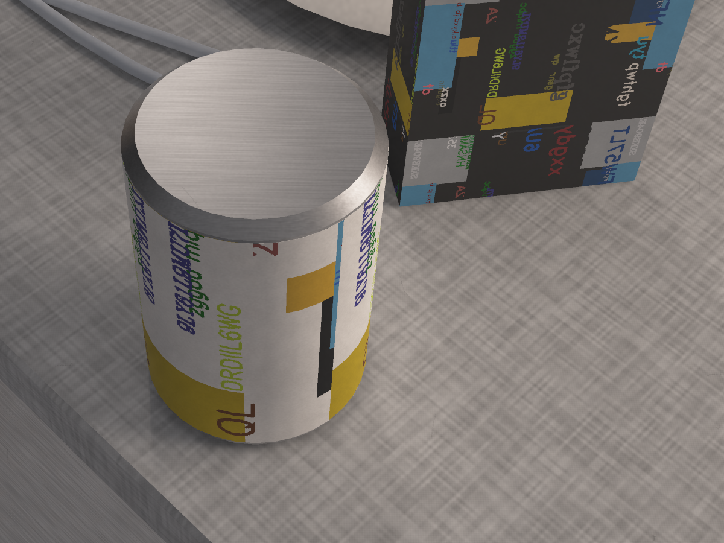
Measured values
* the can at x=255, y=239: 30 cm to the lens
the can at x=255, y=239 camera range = 30 cm
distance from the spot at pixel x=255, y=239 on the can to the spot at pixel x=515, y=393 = 12.7 cm
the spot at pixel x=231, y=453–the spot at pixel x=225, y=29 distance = 18.9 cm
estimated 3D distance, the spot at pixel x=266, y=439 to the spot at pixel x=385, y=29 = 17.9 cm
